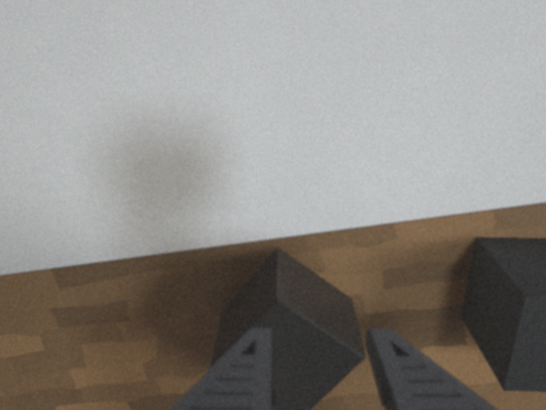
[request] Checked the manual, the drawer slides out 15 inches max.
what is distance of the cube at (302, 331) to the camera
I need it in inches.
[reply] 5.3
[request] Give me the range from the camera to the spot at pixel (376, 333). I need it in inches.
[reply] 4.1
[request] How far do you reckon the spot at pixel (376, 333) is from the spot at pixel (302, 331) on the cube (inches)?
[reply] 1.3
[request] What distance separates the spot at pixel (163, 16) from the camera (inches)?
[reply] 5.4
